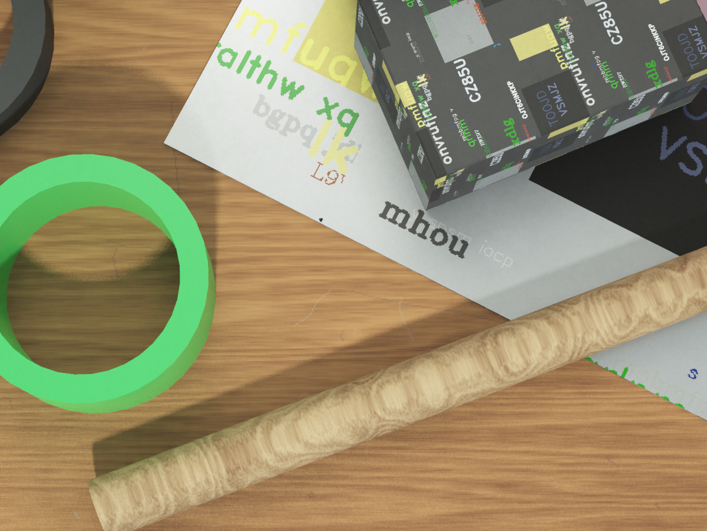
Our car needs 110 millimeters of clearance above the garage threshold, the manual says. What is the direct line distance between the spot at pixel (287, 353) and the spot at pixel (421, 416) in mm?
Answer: 64
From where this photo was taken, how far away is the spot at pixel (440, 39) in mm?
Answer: 665
